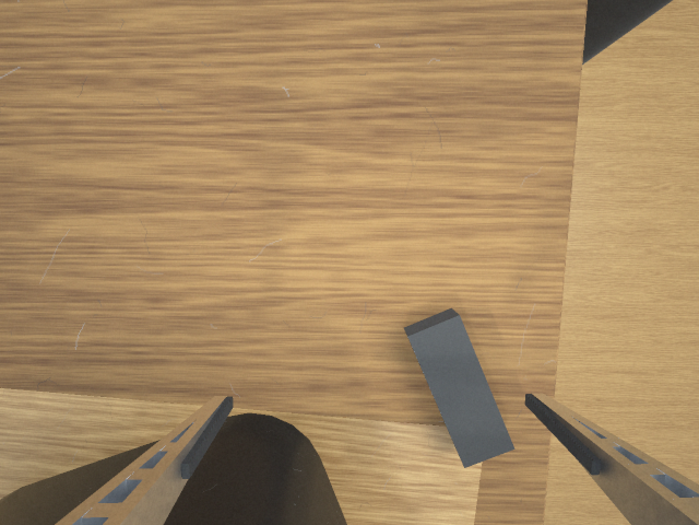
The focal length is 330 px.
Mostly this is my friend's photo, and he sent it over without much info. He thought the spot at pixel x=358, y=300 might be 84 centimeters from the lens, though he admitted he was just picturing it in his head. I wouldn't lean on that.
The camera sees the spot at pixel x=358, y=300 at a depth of 14.8 centimeters.
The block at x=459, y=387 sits 13.9 centimeters from the camera.
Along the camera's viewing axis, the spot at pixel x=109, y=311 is 15.1 centimeters out.
